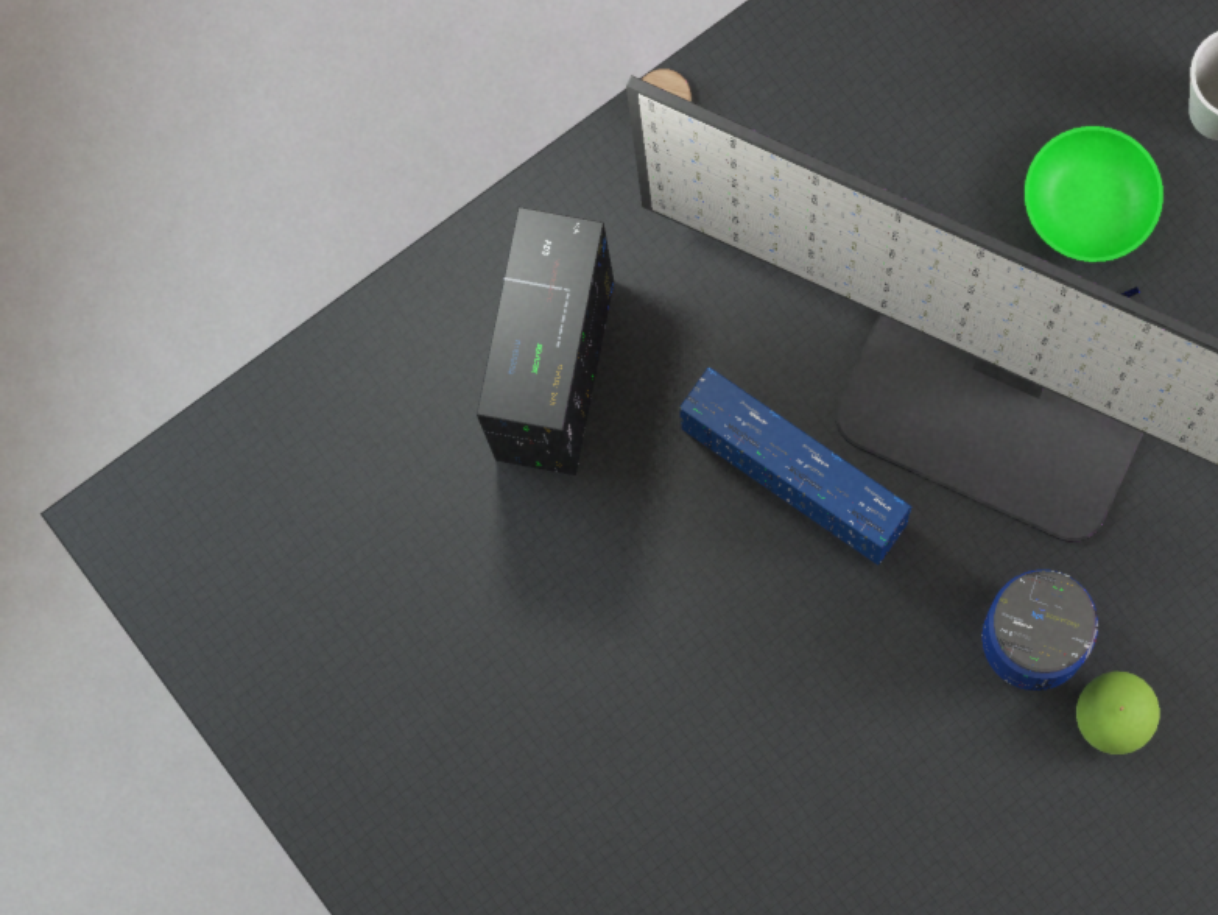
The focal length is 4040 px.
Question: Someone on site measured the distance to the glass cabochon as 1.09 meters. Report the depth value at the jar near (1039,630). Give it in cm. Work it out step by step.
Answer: True size: about 7.6 cm
Edge pixels: (992, 606), (1087, 653)
Apparent size = sqrt((1087 - 992)^2 + (653 - 606)^2) = 106 px
Depth = focal length * true size / apparent size = 4040 * 7.6 / 106 = 289.7 cm
